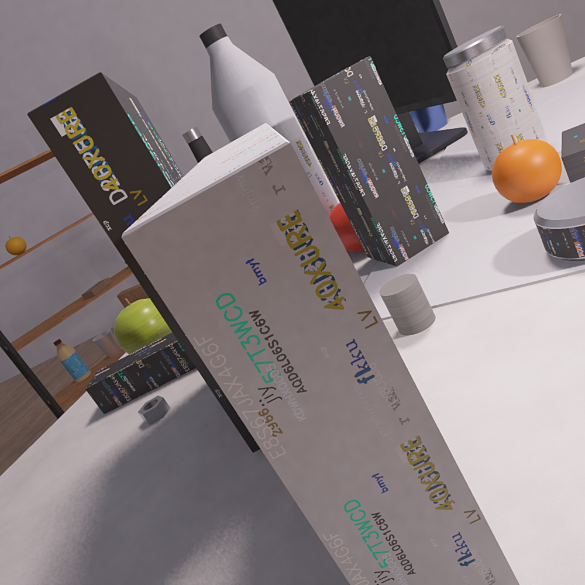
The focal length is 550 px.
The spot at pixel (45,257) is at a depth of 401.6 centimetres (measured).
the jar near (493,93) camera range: 62.5 centimetres.
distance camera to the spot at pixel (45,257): 401.6 centimetres.
